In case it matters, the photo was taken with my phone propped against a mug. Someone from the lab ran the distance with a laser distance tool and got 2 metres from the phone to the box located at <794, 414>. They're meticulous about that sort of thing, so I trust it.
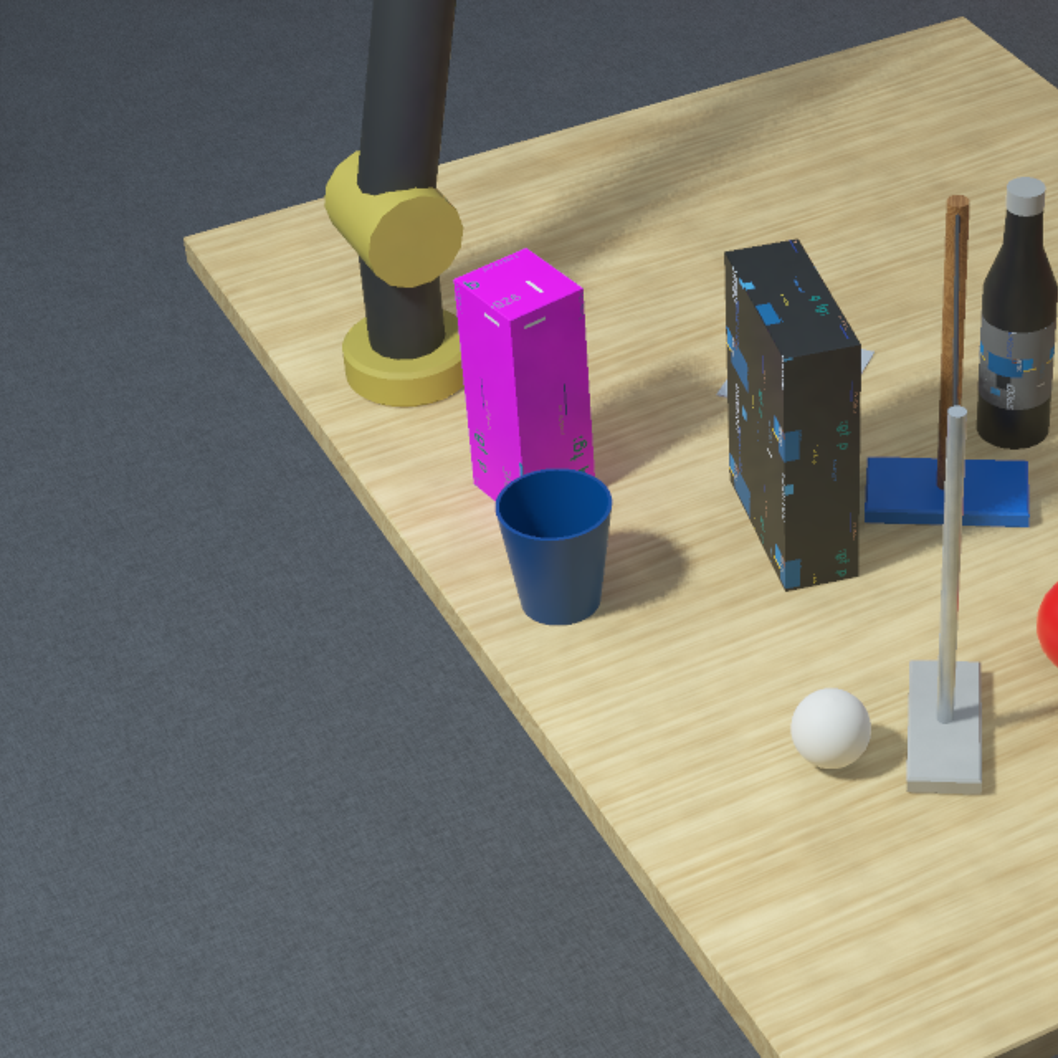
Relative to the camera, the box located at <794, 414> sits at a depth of 2 metres.
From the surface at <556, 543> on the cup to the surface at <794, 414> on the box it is 0.2 metres.
